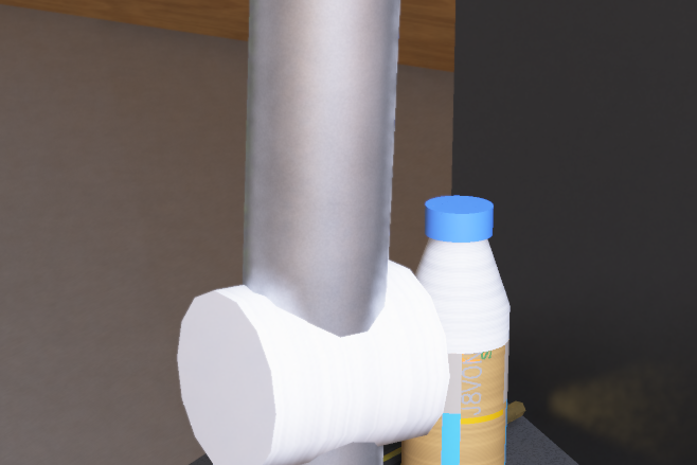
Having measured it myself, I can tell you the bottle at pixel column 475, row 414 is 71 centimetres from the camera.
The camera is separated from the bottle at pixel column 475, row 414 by 71 centimetres.
